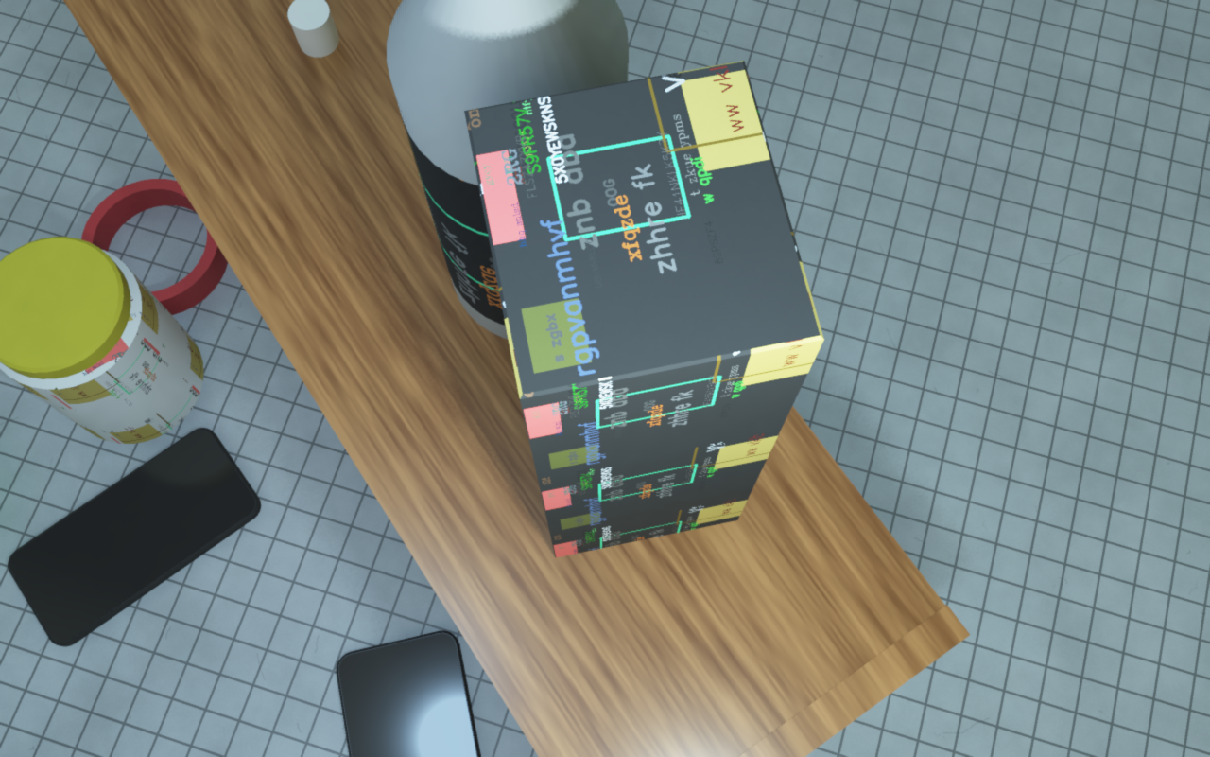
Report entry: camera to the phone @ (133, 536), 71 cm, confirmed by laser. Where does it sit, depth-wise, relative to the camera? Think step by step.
Depth ~ 71.0 cm (your figure)
There's nothing to calculate: the depth is 71.0 cm.
